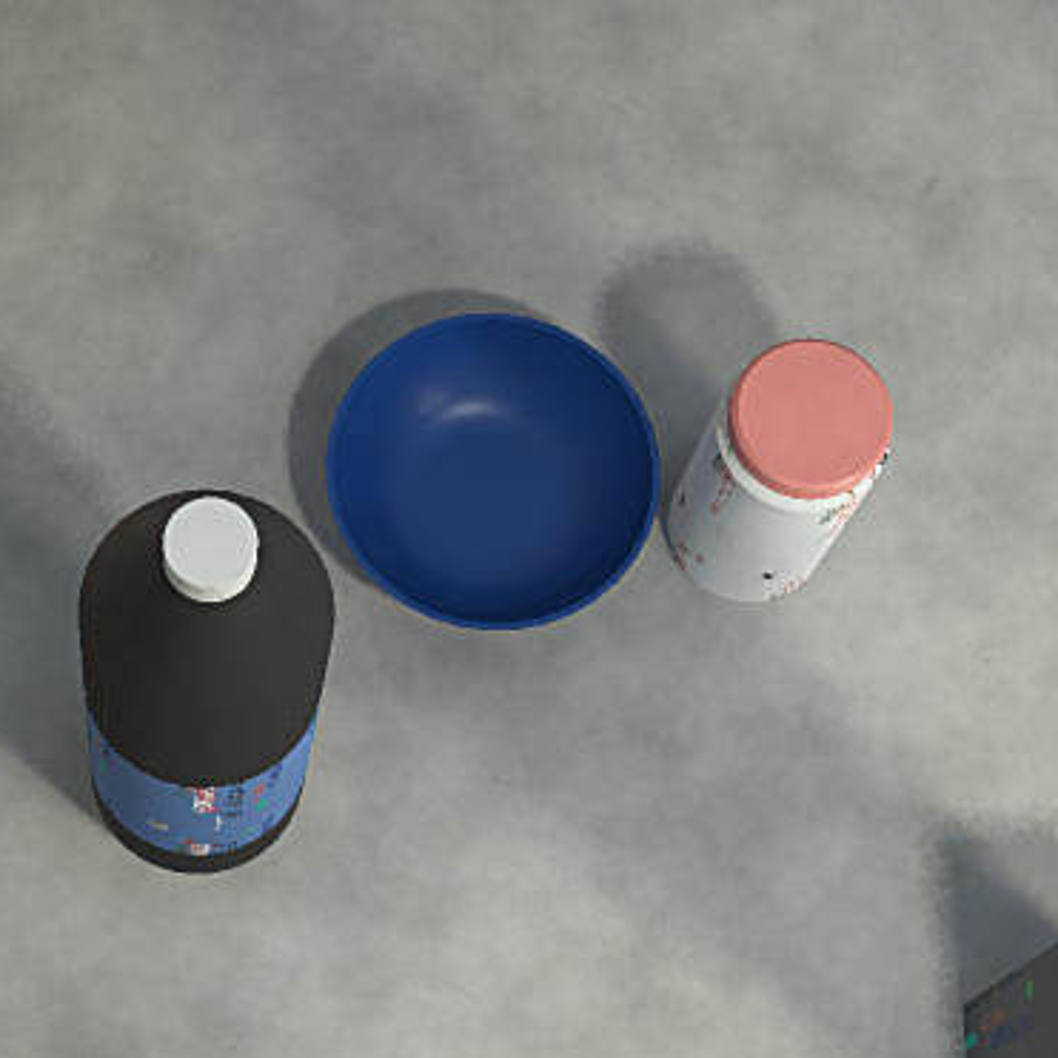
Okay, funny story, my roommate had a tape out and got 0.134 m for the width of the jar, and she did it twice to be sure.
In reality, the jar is 0.134 m wide.
